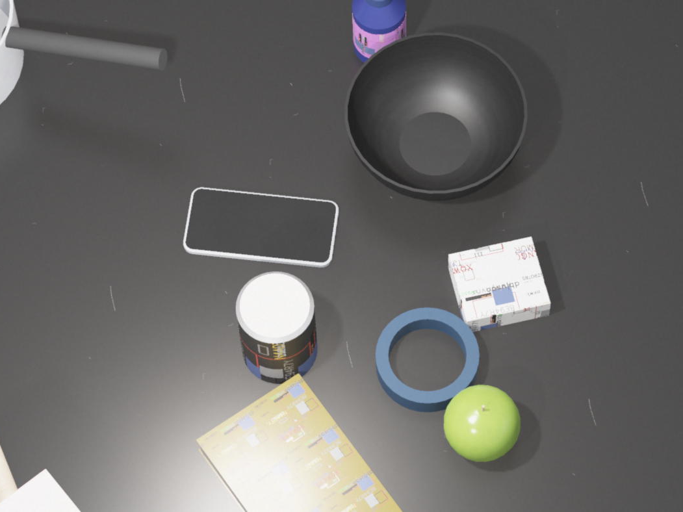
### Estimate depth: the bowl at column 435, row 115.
Approximately 2.53 meters.

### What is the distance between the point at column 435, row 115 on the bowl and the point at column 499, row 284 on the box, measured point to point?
It comes to 0.21 meters.

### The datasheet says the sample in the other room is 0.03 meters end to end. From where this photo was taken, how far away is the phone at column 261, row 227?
Roughly 2.48 meters from the viewpoint.

